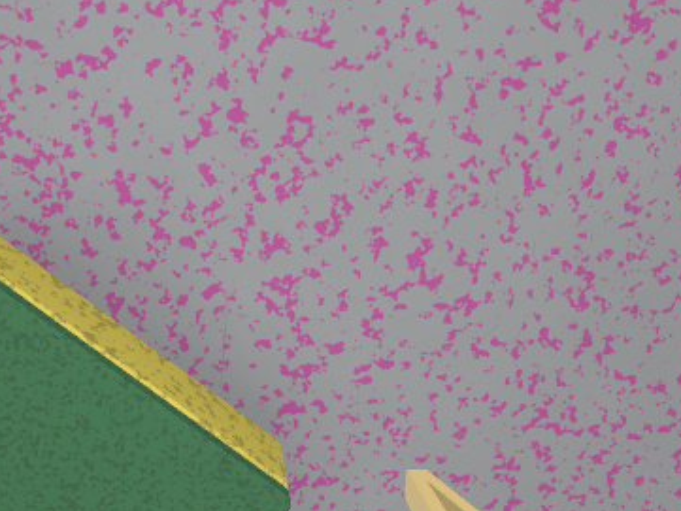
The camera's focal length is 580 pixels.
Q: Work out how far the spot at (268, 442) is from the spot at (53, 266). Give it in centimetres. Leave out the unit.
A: 8.5
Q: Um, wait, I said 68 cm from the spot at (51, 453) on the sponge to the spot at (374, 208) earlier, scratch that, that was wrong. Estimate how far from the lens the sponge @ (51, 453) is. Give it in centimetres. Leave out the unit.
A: 14.1
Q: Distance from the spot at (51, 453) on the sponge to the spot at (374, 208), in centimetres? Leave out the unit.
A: 11.4
